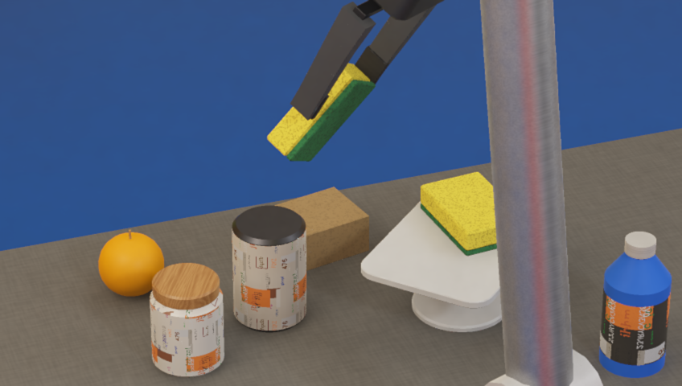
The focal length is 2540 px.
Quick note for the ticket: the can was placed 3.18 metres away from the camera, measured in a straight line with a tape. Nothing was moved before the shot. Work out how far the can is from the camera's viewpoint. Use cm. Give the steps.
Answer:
Depth ≈ 318.0 cm (from the question)
There's nothing to calculate: the depth is 318.0 cm.
